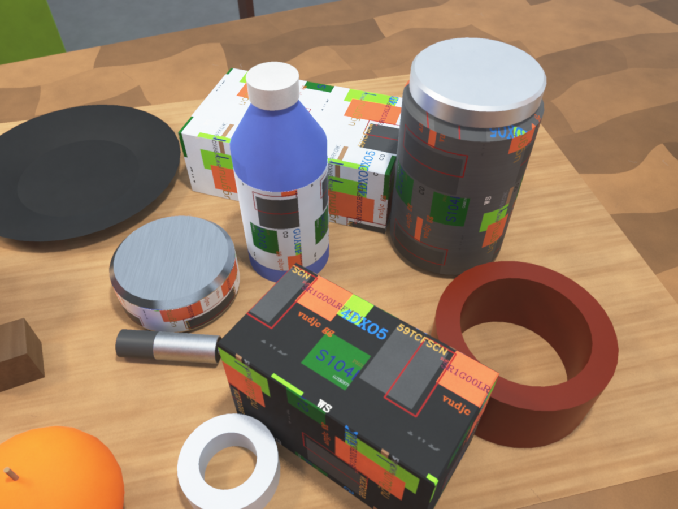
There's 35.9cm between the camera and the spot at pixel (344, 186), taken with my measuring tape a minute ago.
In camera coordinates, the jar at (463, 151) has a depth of 28.1cm.
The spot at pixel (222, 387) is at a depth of 30.5cm.
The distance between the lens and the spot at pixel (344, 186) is 35.9cm.
